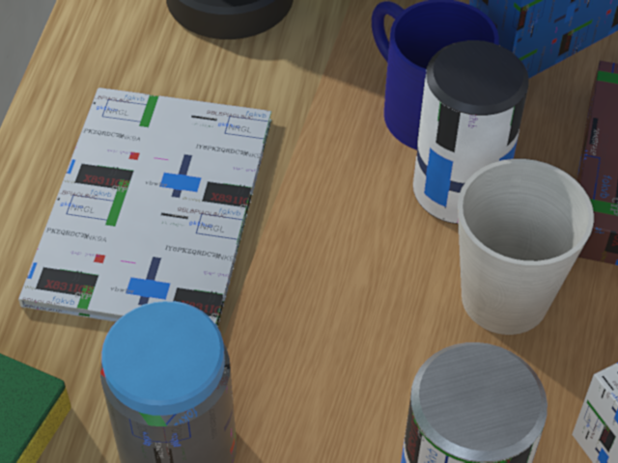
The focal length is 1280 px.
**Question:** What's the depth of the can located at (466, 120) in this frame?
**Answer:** About 81.7 centimeters.

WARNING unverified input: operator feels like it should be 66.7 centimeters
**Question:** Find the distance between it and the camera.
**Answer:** About 81.7 centimeters.

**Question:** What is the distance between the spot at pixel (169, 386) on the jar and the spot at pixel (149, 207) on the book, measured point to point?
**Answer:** About 24 centimeters.

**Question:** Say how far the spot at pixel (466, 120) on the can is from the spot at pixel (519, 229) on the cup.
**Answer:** About 8.9 centimeters.

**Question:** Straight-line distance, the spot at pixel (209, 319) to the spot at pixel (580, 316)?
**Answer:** About 28 centimeters.

